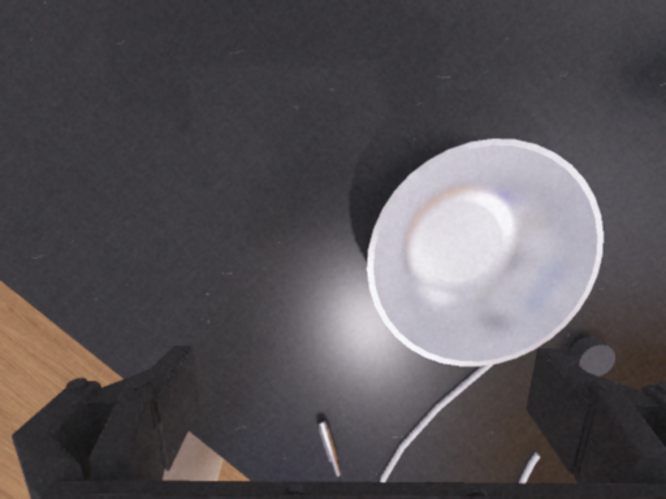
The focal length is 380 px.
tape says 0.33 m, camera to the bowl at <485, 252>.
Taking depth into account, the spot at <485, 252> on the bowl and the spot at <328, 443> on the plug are 0.234 m apart.
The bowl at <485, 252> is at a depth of 0.33 m.
